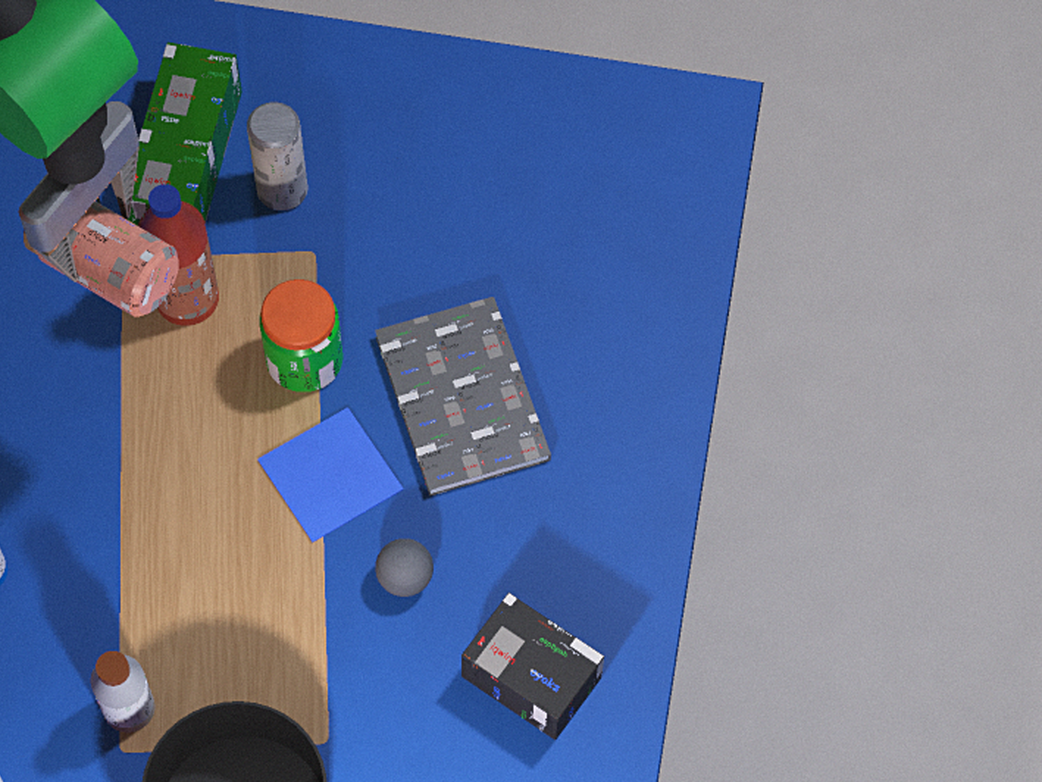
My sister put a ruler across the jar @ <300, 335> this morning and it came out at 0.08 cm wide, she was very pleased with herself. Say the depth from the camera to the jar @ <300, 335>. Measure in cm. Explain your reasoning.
0.08 cm can't be right, so I'll go by the picture.
Actual size ≈ 7.7 cm
Opposite edges: (262, 342), (339, 329)
Size in pixels = √((339 − 262)² + (342 − 329)²) = 78 px
Focal length ≈ 2530 px
Depth = focal length × actual size ÷ size in pixels = 2530 × 7.7 ÷ 78 = 249.8 cm
